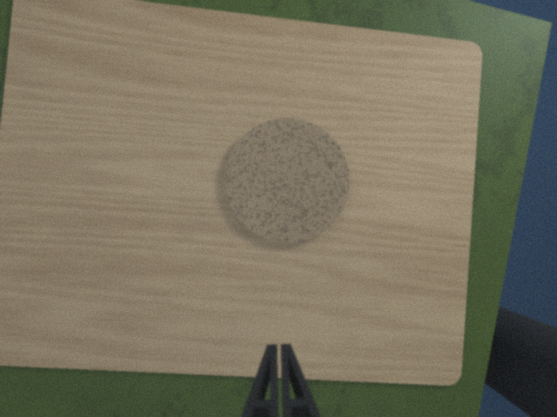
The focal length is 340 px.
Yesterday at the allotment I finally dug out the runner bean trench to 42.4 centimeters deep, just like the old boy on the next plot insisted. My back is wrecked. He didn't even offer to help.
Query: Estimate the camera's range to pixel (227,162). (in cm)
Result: 27 centimeters
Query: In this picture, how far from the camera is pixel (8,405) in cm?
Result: 26 centimeters
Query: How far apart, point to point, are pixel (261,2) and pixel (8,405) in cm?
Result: 37.8 centimeters
